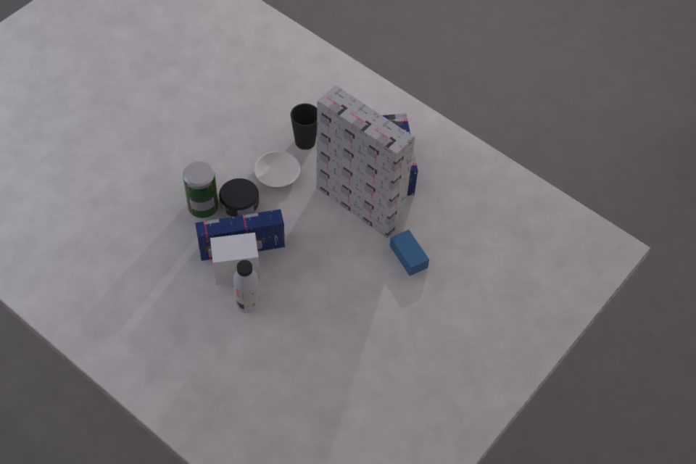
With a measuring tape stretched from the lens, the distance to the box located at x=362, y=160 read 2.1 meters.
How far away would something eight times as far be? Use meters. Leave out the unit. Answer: 16.8
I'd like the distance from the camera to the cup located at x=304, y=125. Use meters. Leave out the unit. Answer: 2.29
